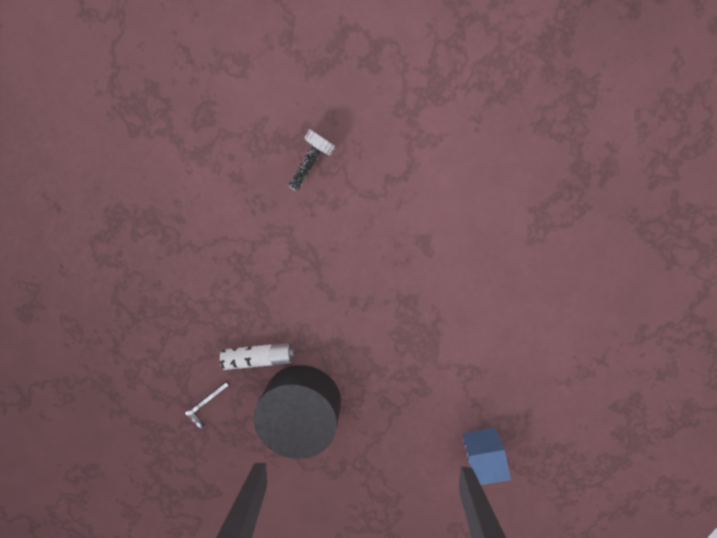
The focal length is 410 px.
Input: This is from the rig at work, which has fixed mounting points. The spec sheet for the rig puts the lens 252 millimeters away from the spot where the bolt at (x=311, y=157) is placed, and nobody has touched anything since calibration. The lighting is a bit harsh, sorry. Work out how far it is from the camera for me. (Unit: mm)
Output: 252 millimeters
